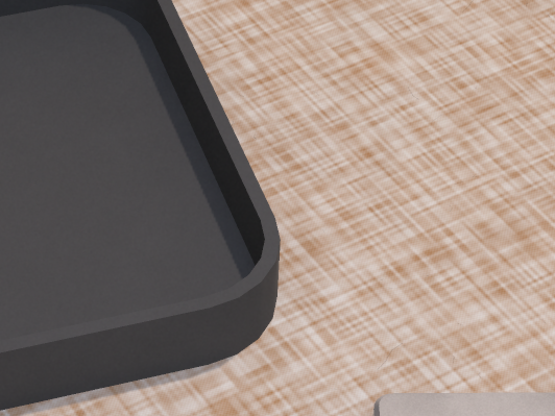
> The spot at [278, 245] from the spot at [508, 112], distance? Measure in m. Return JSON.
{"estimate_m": 0.174}
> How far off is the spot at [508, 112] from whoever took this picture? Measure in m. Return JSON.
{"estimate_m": 1.046}
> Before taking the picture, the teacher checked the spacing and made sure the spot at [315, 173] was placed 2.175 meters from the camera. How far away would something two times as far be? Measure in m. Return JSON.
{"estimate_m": 4.35}
